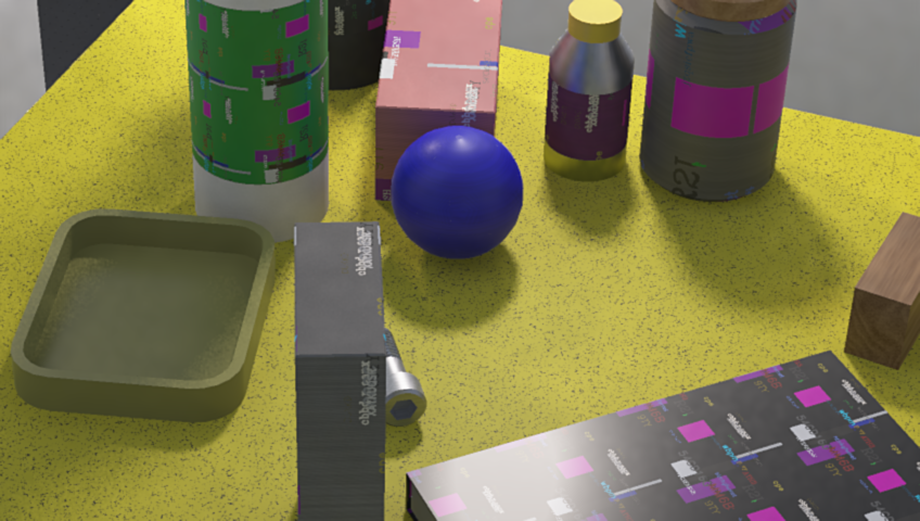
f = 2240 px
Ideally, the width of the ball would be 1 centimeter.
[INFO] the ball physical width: 7.2 centimeters
